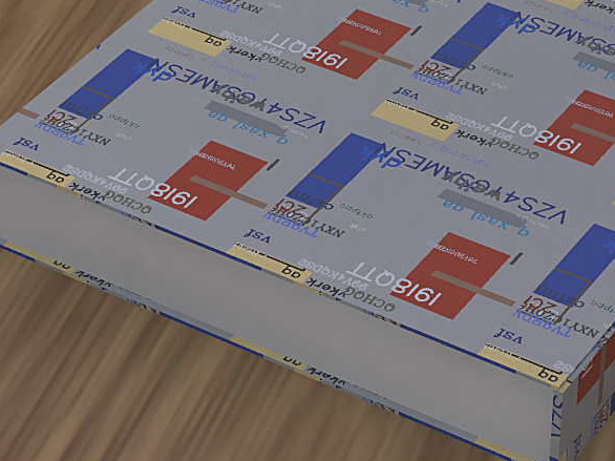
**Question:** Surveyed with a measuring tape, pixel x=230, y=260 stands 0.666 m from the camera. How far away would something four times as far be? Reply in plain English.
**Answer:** That comes to 2.664 m.

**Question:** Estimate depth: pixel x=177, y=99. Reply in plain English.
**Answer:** The depth of pixel x=177, y=99 is 0.71 m.

